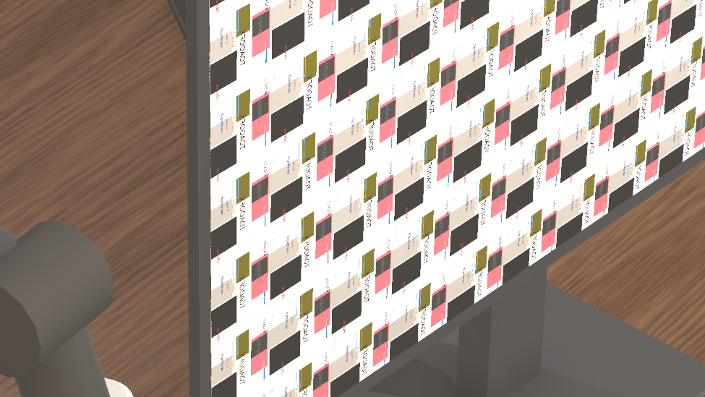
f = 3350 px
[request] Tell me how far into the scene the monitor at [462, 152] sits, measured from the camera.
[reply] 1.96 m.
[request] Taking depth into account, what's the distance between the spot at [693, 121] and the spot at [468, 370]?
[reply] 0.22 m.
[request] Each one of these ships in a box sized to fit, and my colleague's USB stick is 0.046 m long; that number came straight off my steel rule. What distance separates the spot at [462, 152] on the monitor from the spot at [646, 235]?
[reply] 0.38 m.
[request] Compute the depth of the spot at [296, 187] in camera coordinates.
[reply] 1.84 m.
